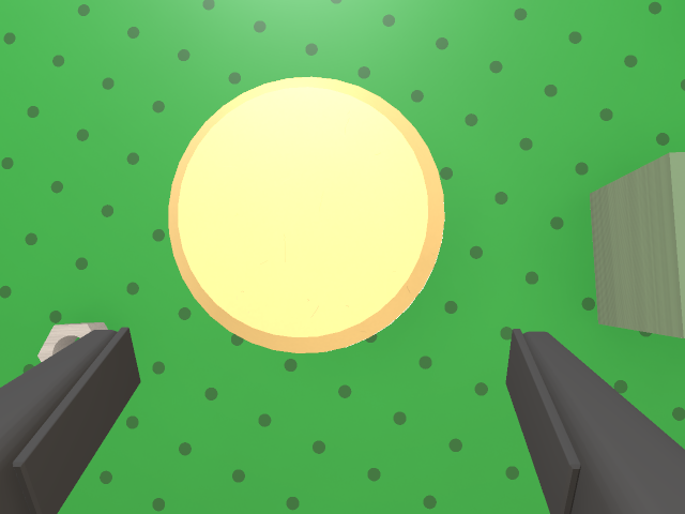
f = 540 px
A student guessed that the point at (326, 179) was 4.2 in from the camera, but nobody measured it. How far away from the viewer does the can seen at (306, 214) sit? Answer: Close to 4.9 in.
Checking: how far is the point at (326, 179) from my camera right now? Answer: Roughly 4.9 in.
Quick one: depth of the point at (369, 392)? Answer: About 9.5 in from the camera.
